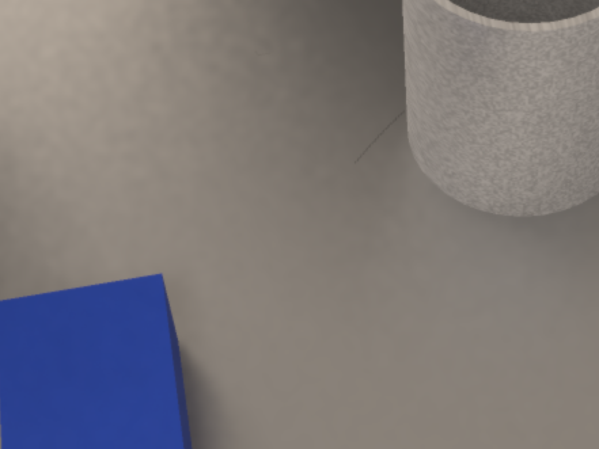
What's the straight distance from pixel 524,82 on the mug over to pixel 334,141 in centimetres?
9.8 centimetres
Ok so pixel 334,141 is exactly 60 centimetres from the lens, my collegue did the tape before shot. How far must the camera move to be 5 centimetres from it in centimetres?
55 centimetres
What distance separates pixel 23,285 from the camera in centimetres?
57.5 centimetres
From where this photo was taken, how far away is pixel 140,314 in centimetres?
51.9 centimetres
